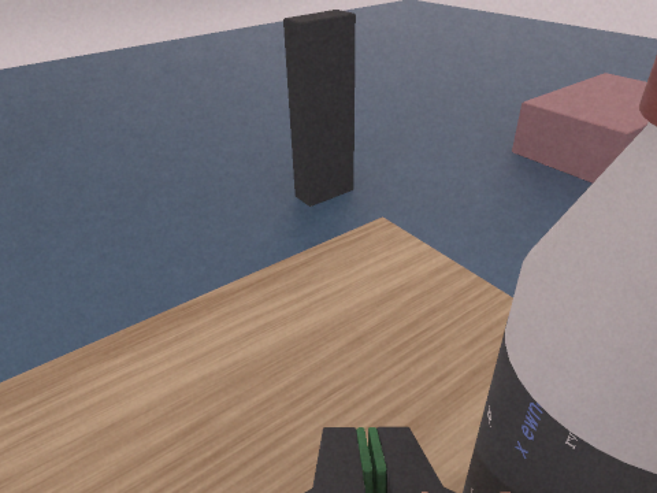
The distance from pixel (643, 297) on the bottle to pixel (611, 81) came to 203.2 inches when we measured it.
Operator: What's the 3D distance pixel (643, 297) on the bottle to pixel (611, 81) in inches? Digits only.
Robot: 203.2
